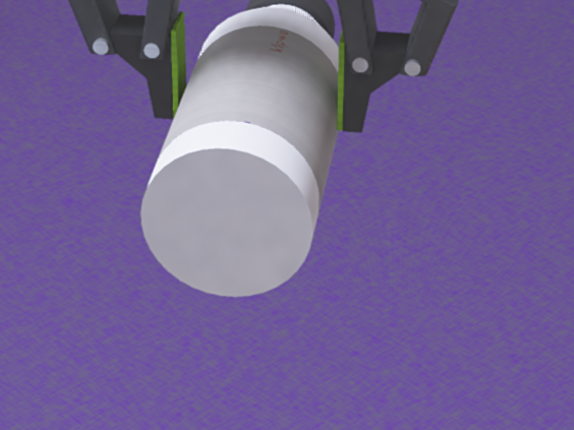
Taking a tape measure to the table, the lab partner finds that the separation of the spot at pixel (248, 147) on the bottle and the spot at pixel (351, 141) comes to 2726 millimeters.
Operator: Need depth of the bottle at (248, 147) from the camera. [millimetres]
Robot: ~630 millimetres
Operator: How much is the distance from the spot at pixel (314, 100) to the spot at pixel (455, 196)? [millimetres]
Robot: ~2518 millimetres
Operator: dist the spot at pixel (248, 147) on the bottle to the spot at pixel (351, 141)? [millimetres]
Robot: 2726 millimetres
